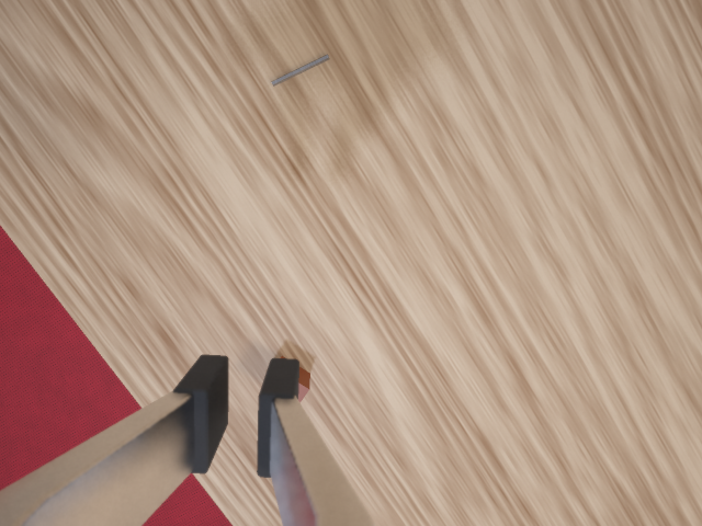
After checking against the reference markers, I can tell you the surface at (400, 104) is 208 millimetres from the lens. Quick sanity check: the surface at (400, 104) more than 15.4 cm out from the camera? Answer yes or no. Yes.
